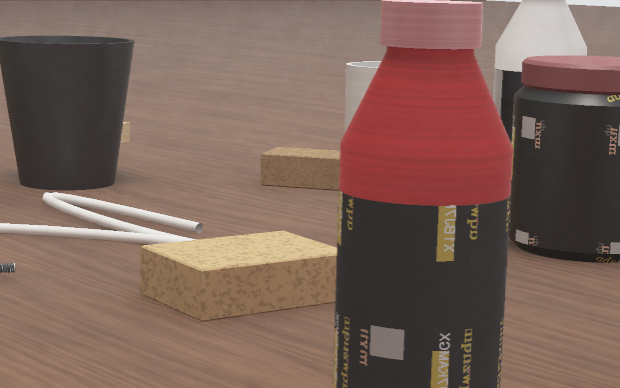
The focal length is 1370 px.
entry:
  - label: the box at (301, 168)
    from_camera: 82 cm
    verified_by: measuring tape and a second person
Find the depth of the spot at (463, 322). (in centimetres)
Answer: 35.3 cm
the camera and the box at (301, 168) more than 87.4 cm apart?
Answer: no
